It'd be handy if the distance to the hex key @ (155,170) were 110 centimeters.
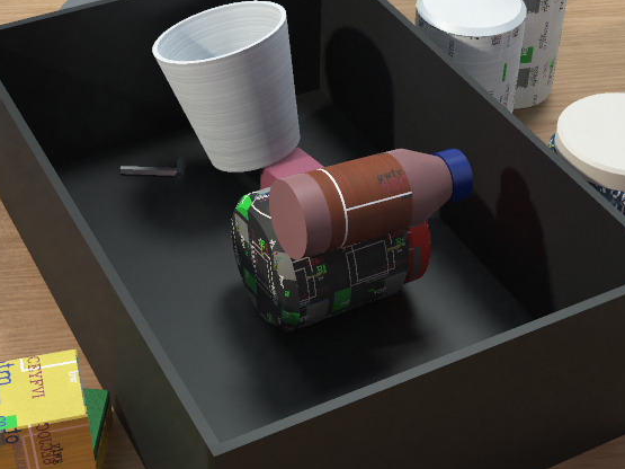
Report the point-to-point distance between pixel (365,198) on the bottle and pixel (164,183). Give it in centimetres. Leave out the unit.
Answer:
23.3
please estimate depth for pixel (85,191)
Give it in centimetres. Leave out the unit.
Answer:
86.7
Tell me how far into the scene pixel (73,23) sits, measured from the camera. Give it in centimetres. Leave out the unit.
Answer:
82.6
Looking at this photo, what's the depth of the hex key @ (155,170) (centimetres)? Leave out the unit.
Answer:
87.6
